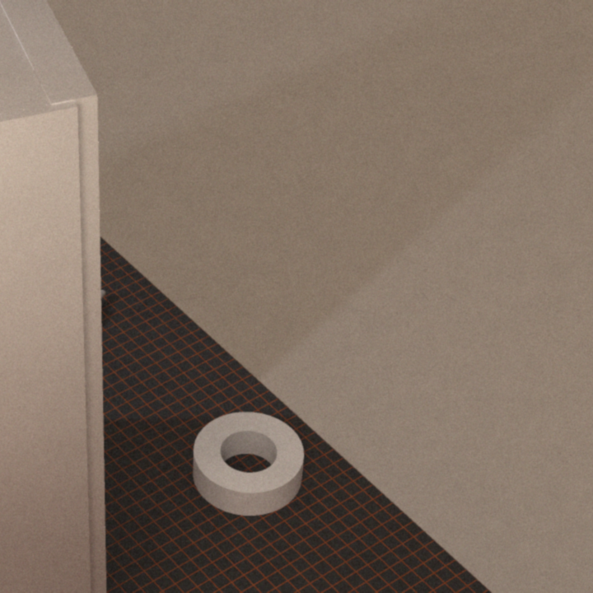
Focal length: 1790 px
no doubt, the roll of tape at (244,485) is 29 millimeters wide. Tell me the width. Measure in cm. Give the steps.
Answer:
Actual size = 2.9 cm (your figure)
No estimate is needed, so the answer is 2.9 cm.
